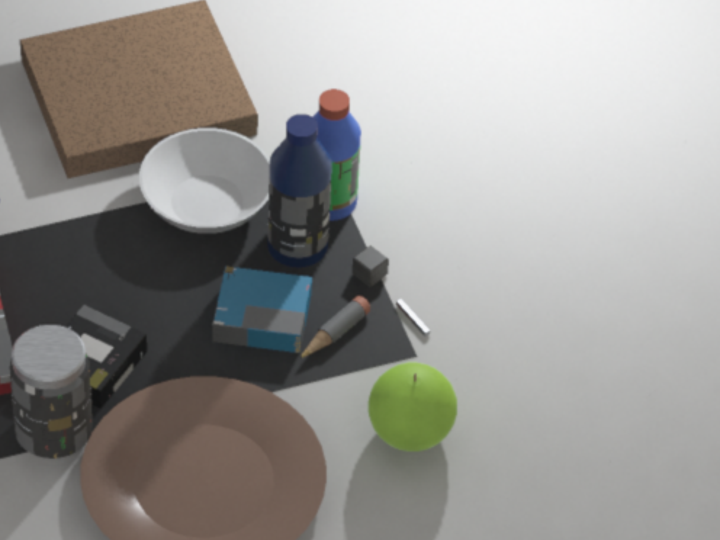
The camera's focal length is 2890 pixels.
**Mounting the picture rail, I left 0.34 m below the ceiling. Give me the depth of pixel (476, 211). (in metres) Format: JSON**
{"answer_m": 2.87}

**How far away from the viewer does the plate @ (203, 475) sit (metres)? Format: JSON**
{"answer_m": 2.64}

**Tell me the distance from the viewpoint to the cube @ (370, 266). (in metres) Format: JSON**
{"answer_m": 2.79}

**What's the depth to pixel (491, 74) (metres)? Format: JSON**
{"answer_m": 3}

